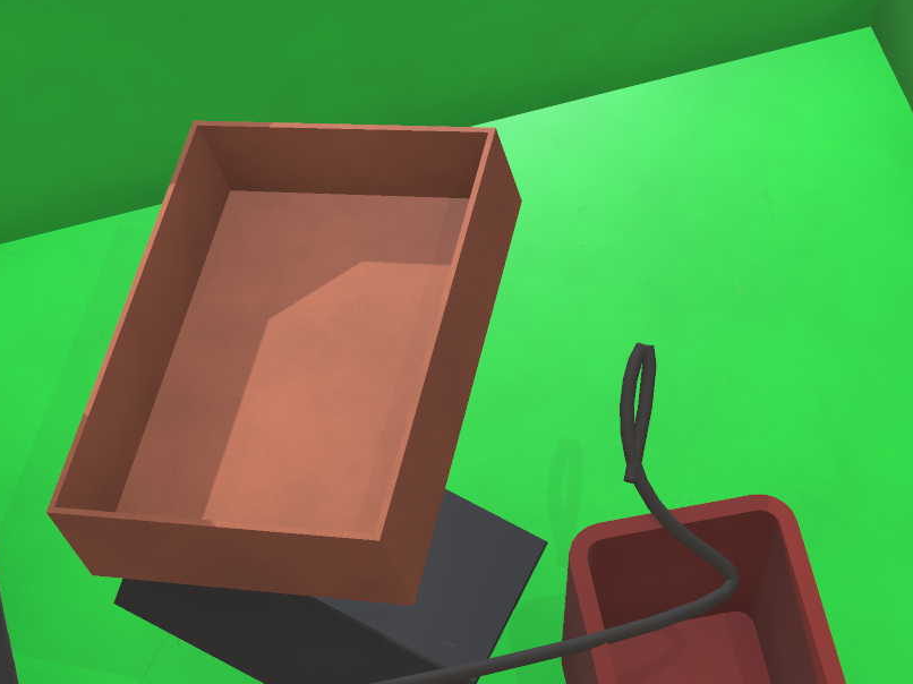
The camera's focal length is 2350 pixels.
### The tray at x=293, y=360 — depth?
about 78.1 centimeters

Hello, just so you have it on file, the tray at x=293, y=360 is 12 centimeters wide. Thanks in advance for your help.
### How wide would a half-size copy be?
6 centimeters

